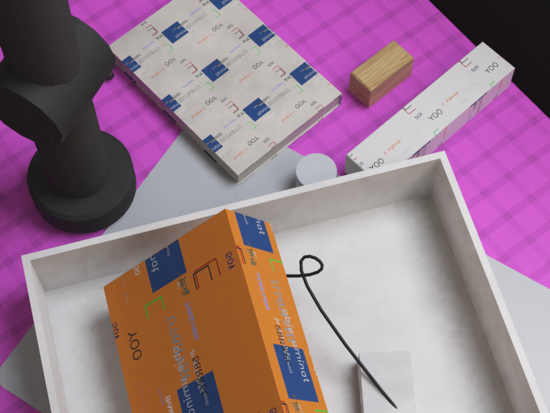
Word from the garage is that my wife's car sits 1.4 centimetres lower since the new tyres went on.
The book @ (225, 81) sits 118 centimetres from the camera.
